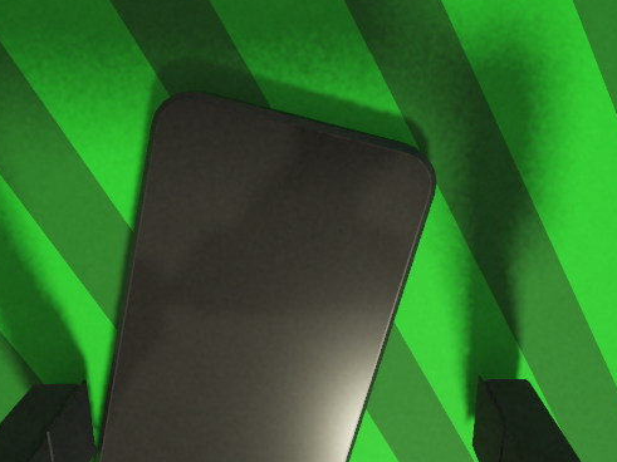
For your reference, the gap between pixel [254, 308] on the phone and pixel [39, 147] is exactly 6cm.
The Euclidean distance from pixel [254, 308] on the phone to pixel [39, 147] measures 6cm.
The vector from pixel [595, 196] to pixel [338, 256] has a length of 6cm.
